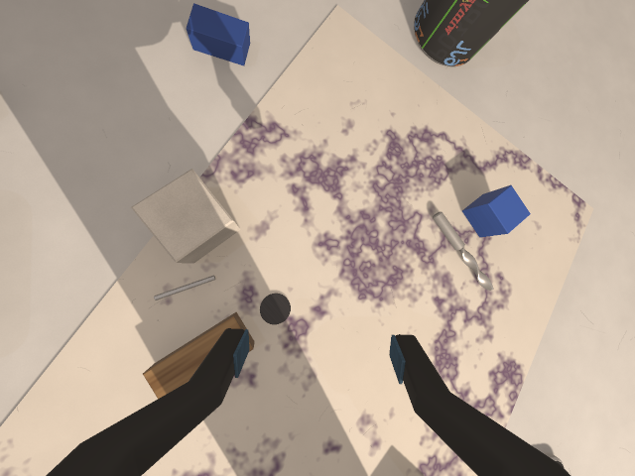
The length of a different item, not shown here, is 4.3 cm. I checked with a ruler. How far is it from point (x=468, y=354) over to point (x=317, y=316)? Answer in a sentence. It's about 14.8 cm.
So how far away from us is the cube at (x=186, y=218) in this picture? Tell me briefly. 16.1 cm, roughly.
